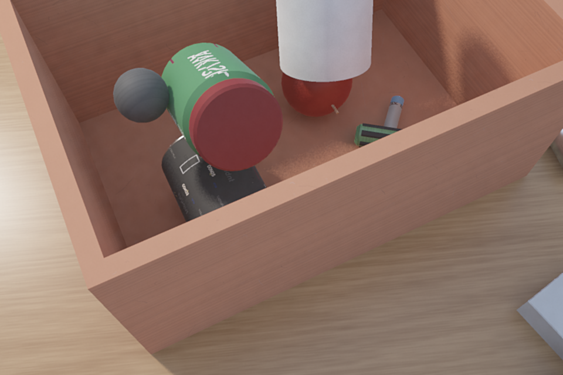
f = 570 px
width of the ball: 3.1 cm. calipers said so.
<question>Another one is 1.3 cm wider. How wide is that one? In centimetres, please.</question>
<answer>4.4 cm</answer>
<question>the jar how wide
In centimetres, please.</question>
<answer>About 5.4 cm</answer>
